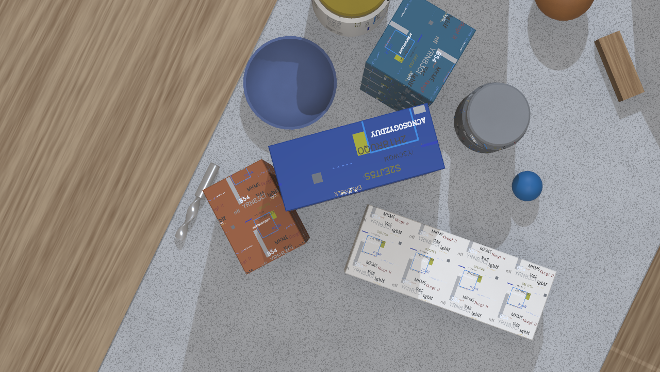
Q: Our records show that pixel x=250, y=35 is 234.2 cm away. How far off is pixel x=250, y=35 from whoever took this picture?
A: Depth: 234.2 cm.
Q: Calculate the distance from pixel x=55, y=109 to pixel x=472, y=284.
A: 136 cm
